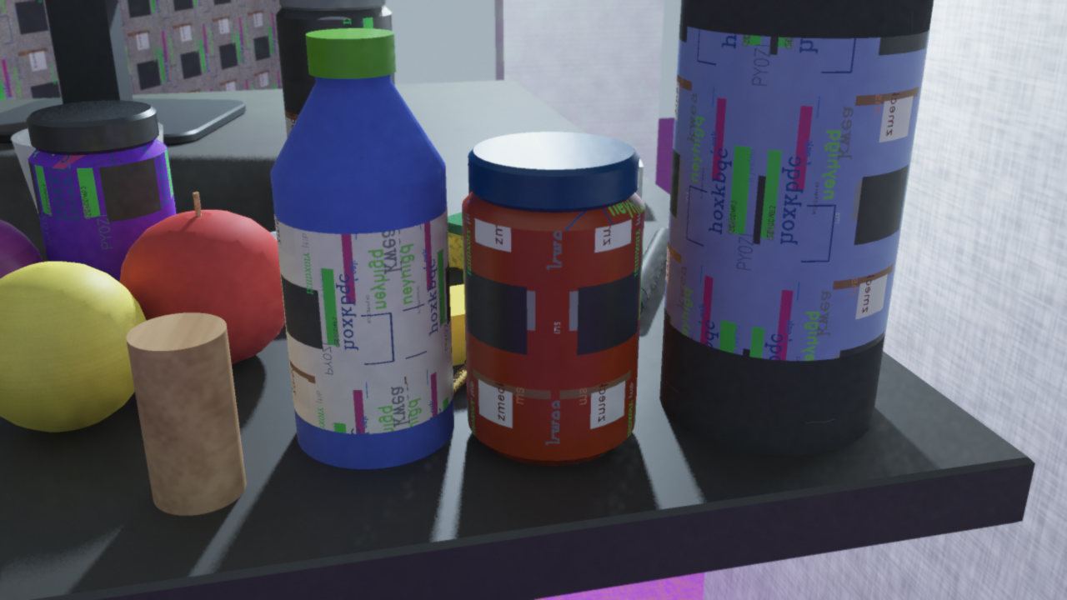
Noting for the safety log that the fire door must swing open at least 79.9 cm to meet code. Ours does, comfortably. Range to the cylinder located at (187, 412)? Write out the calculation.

Physical size ≈ 6.9 cm
Opposite edges: (173, 314), (206, 513)
Apparent size = √((206 - 173)² + (513 - 314)²) = 202 px
Focal length ≈ 980 px
Depth = focal length × physical size / apparent size = 980 × 6.9 / 202 = 33.5 cm
